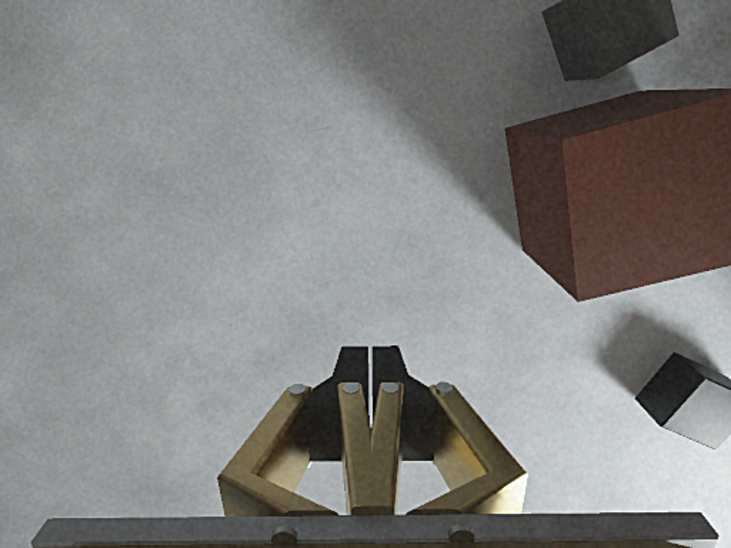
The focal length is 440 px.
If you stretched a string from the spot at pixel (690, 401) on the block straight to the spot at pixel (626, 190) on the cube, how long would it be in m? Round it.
Approx. 0.13m

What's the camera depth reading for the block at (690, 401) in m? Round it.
Approx. 0.21m

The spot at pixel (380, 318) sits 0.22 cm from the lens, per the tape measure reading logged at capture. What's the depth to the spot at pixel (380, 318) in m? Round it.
Roughly 0.22m. The 0.22 cm figure must have the wrong number or unit.

